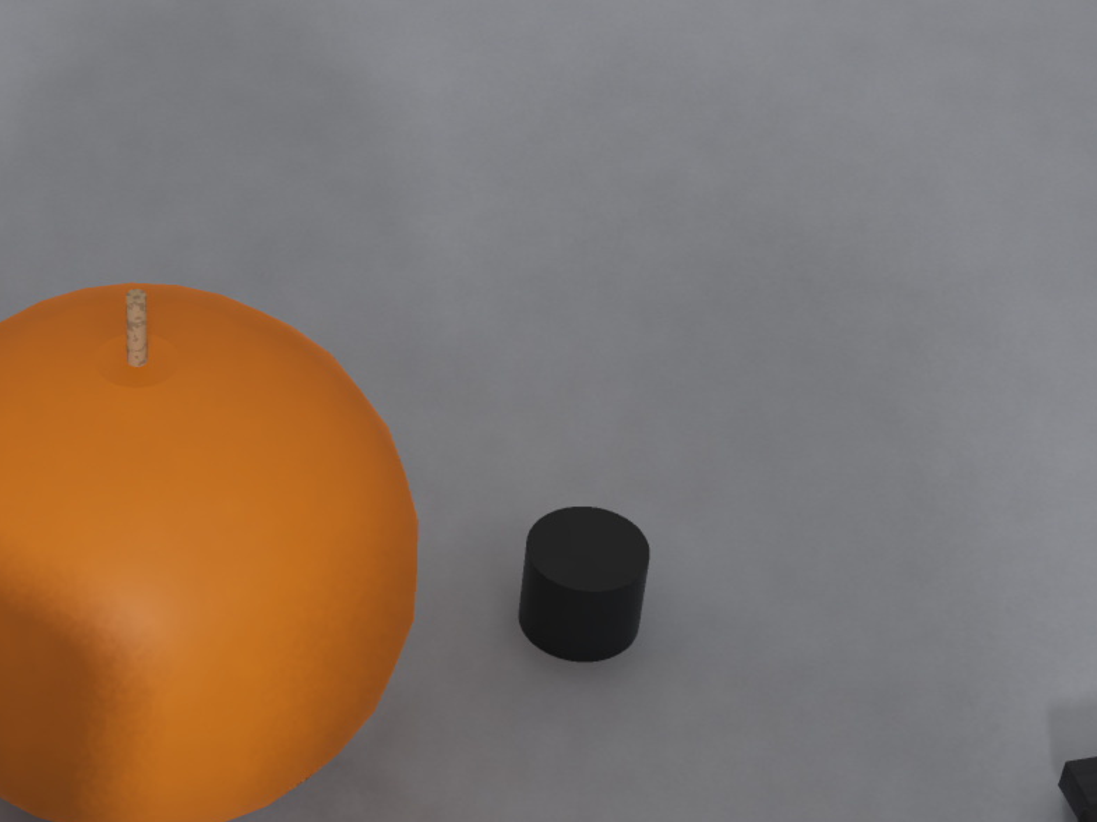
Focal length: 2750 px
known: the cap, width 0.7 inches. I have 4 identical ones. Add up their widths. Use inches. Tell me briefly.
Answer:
That would be 2.8 inches.
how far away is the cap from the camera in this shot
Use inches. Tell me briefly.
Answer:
The camera is 15.7 inches from the cap.
